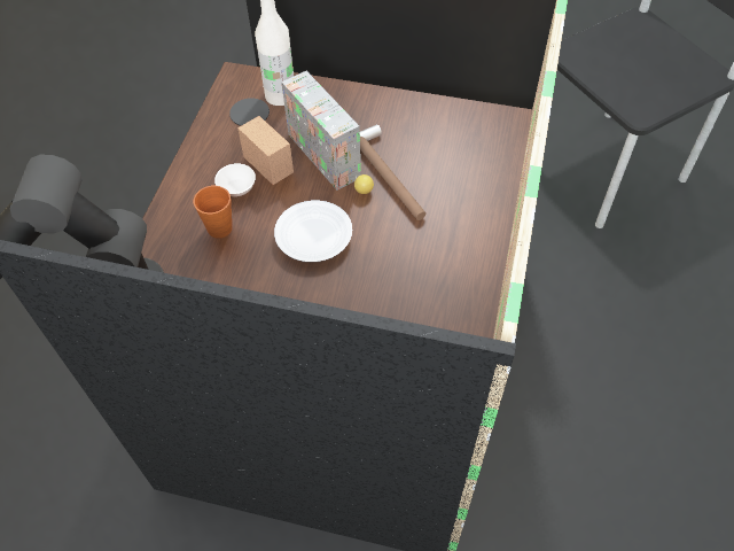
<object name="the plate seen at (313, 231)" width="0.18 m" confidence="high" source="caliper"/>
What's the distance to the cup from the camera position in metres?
The cup is at a depth of 1.8 m.
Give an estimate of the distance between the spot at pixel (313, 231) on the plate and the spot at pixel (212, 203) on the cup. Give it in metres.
Measured point to point, the spot at pixel (313, 231) on the plate and the spot at pixel (212, 203) on the cup are 0.25 m apart.
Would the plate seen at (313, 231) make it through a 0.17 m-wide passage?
no
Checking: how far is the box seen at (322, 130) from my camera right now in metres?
The camera sees the box seen at (322, 130) at a depth of 1.77 m.
